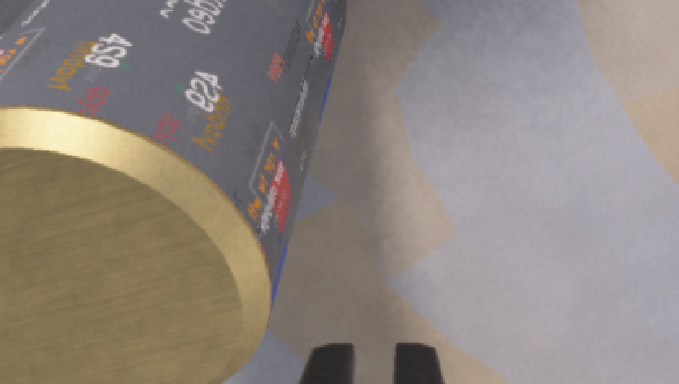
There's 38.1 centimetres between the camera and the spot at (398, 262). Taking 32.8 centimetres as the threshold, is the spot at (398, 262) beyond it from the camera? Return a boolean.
True

